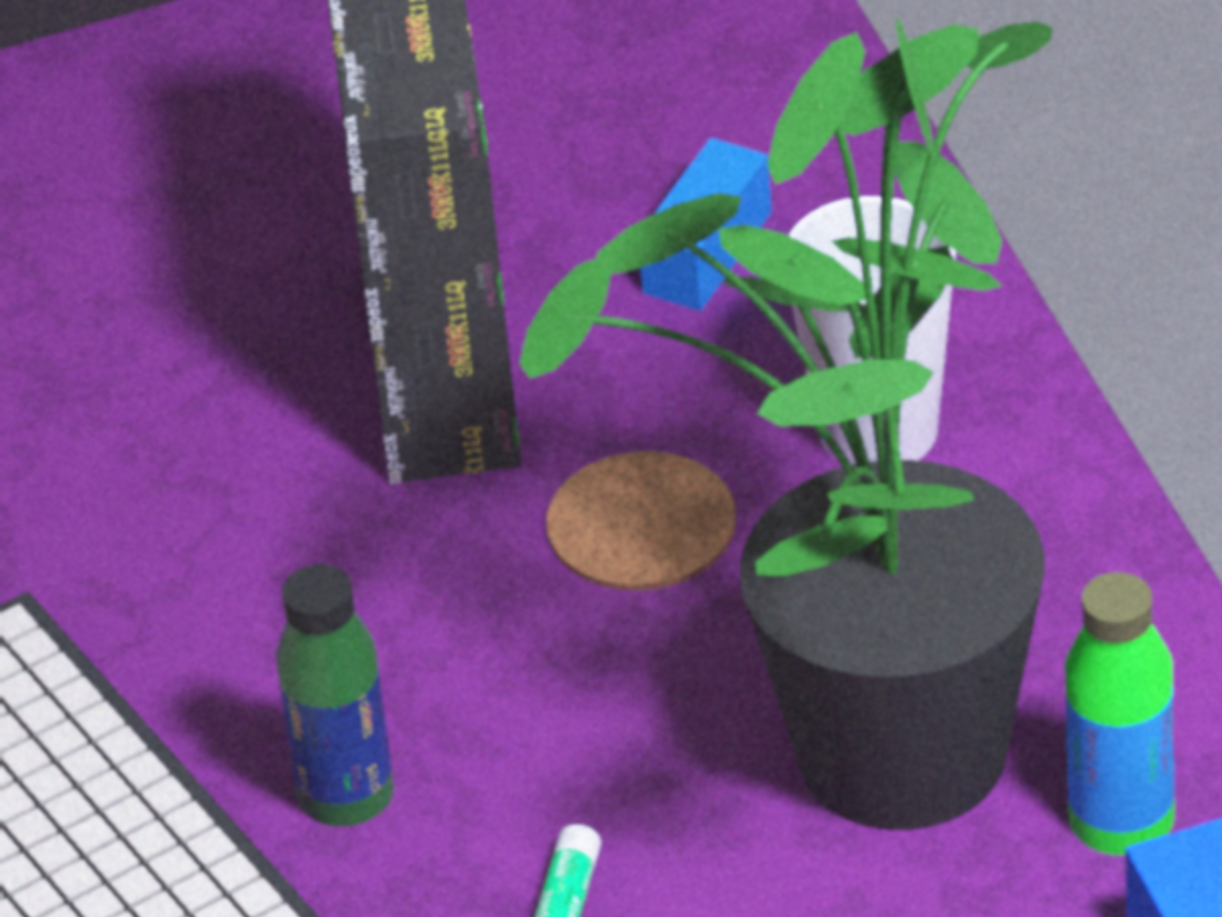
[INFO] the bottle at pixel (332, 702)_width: 0.04m.
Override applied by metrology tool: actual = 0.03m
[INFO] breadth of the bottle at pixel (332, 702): 0.03m.
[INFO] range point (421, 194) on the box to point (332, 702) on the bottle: 0.17m.
